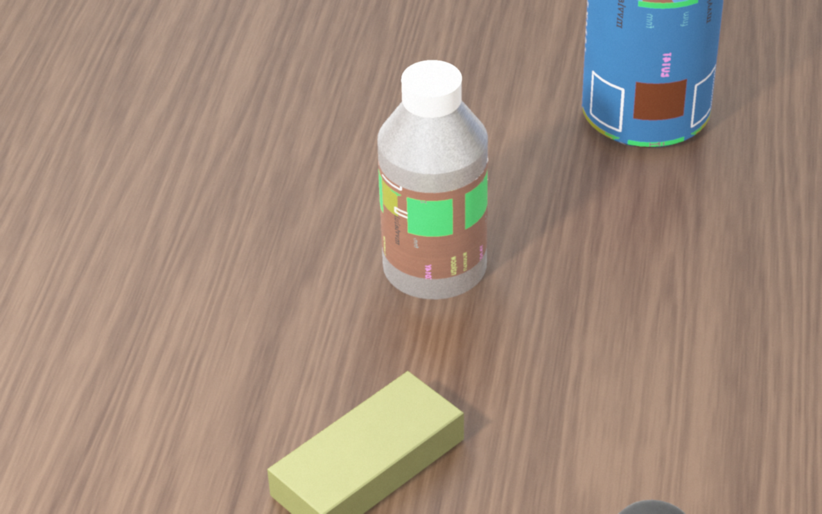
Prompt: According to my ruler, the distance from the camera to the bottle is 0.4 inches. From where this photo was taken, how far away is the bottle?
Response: 0.4 inches can't be right. It looks like about 36.7 inches.

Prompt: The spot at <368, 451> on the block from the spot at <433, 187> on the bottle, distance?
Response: approx. 5.6 inches

